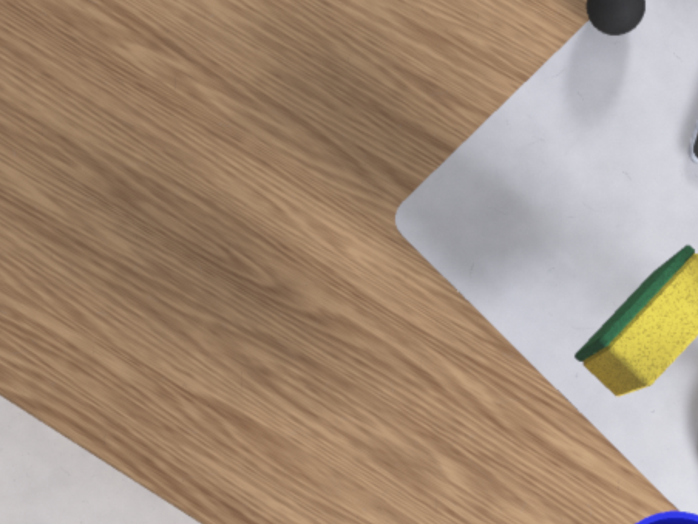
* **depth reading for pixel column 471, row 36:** 37 inches
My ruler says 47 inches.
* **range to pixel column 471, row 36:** 47 inches
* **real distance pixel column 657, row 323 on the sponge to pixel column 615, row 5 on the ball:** 13 inches
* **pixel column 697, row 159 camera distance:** 46 inches
